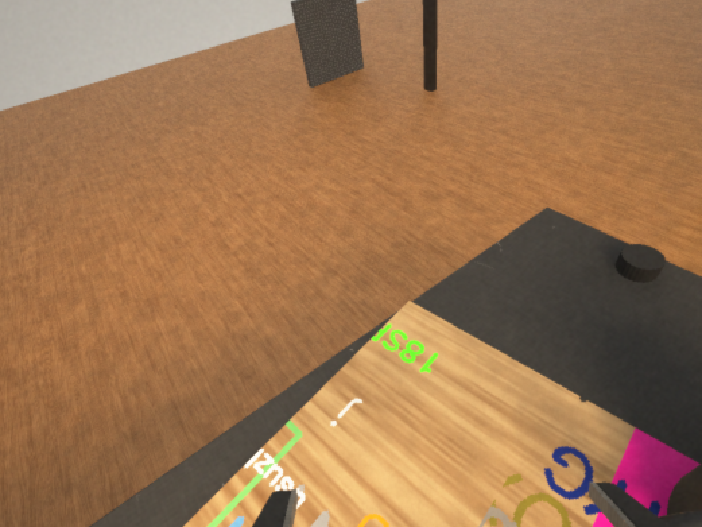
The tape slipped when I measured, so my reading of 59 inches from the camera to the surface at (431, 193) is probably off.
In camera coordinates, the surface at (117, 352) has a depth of 47 inches.
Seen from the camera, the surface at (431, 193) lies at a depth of 61 inches.
